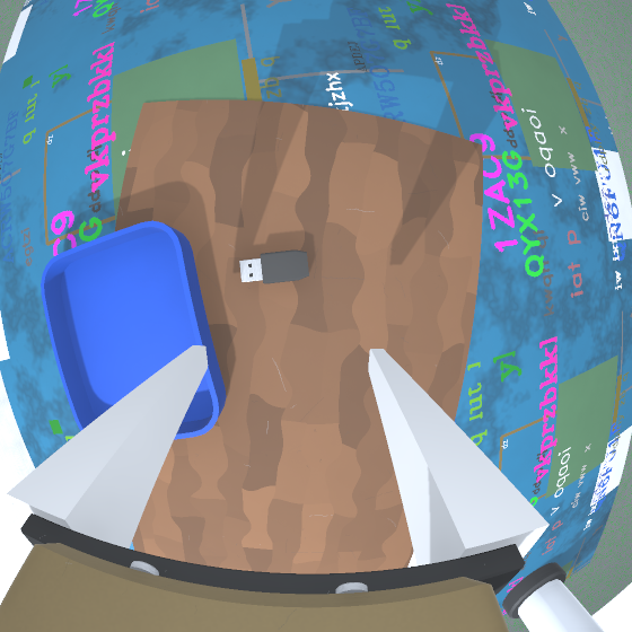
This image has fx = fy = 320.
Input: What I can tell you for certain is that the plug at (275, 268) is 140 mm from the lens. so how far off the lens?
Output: 140 mm
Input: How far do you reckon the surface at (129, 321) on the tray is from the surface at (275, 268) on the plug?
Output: 79 mm
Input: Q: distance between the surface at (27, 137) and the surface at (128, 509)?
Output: 228 mm
